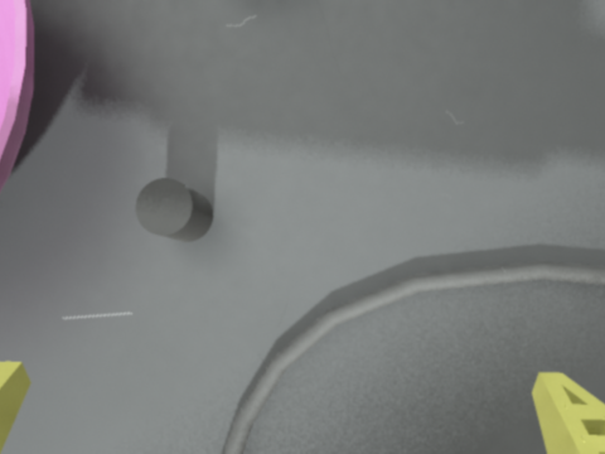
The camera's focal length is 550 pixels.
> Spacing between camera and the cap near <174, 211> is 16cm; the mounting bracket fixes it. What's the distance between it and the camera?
16cm.
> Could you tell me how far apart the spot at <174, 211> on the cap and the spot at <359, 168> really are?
5.9cm.
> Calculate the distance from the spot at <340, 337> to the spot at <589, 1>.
13.4cm.
